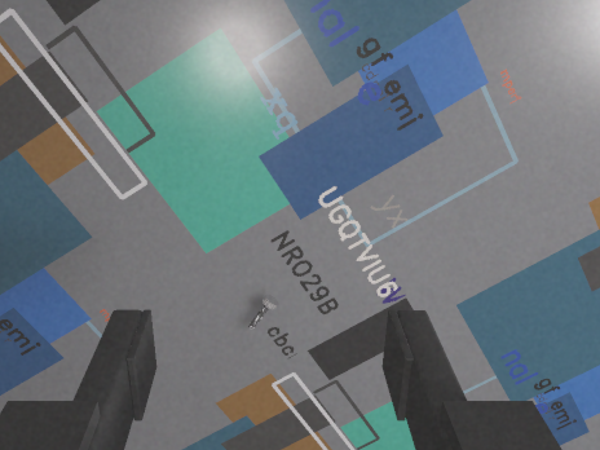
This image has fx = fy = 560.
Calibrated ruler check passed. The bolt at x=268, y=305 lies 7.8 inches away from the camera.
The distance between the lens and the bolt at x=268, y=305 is 7.8 inches.
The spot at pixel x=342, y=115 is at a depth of 7 inches.
